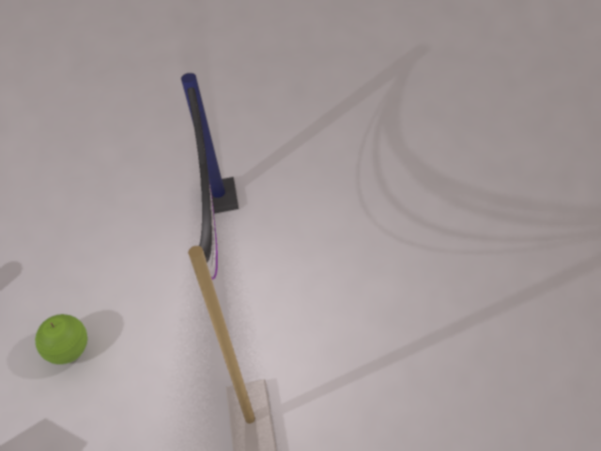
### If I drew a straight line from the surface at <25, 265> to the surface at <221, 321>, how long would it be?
56.5 centimeters.

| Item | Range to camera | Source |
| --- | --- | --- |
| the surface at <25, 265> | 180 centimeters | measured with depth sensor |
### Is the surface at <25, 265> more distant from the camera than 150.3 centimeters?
Yep.

